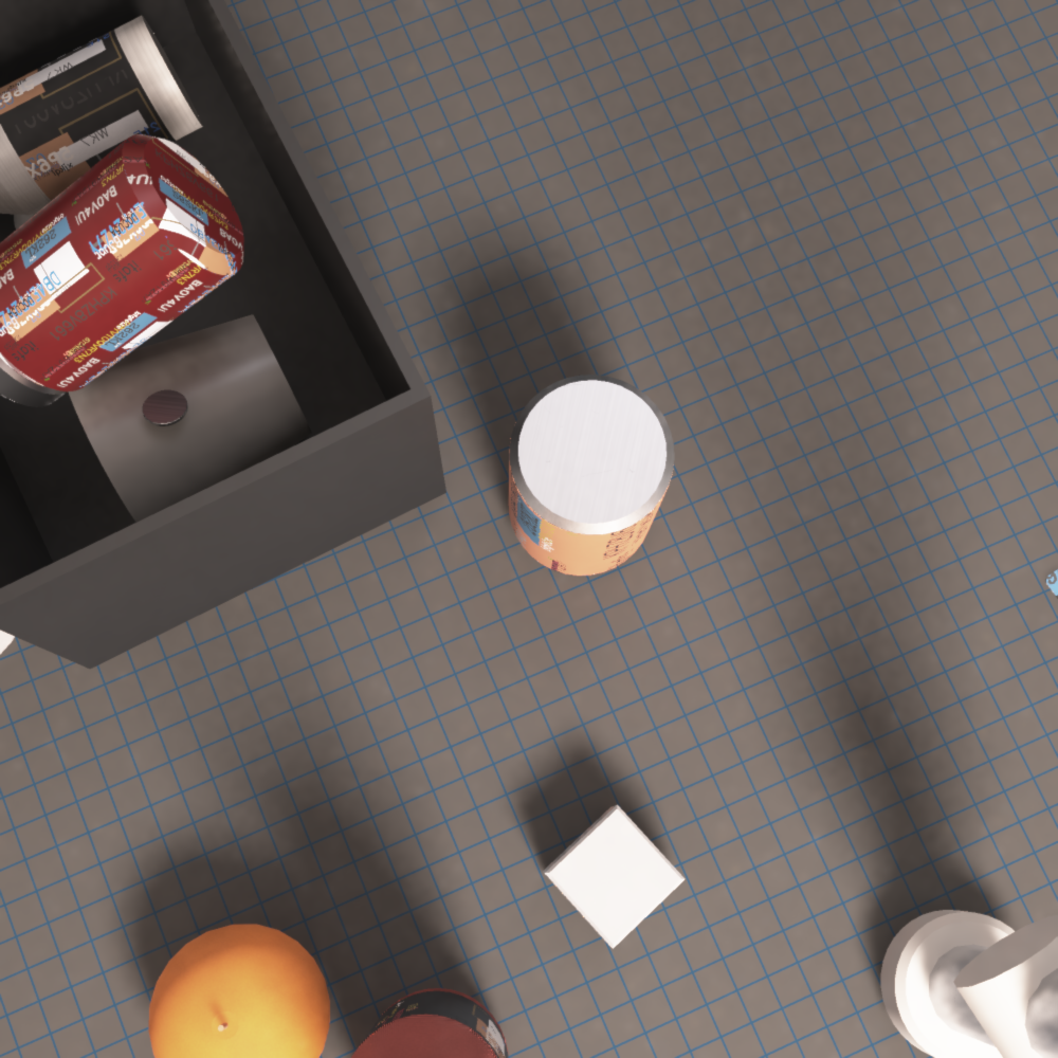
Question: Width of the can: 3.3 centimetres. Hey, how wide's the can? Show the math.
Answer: Physical size ≈ 3.3 cm (as stated)
There's nothing to calculate: the width is 3.3 cm.
